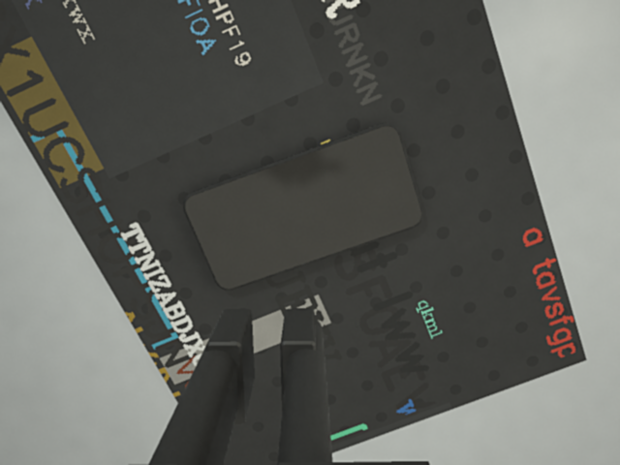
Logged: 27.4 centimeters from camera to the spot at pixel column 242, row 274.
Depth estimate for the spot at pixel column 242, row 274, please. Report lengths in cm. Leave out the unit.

27.4

